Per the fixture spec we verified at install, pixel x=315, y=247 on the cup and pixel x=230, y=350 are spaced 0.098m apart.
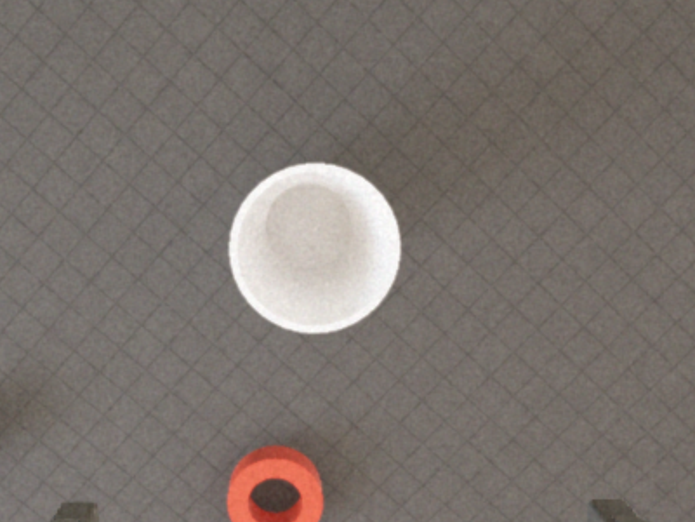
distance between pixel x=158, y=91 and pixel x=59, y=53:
0.07m
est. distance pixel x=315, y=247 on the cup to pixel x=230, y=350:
0.098m
